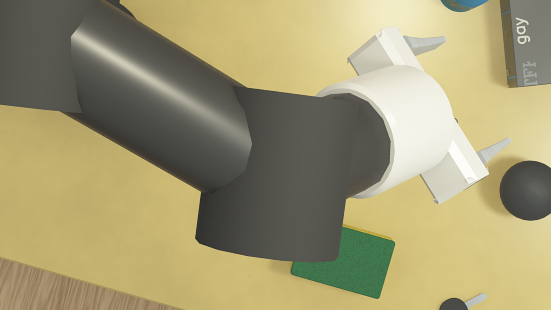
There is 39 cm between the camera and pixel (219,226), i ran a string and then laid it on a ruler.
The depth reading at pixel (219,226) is 39 cm.
